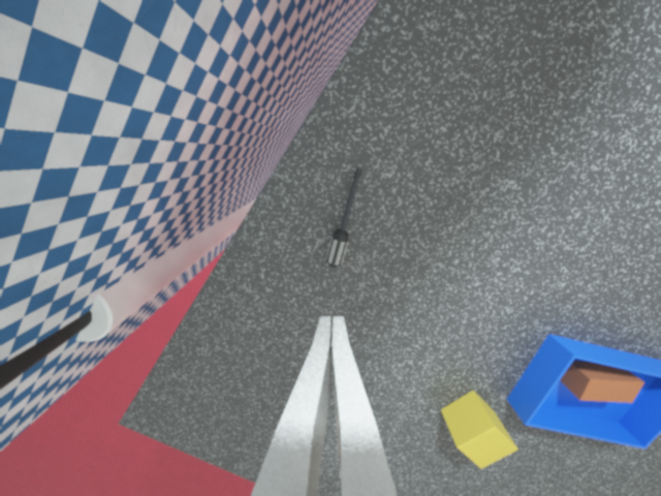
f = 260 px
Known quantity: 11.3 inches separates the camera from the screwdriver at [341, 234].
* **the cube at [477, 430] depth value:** 13.4 inches
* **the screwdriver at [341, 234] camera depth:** 11.3 inches
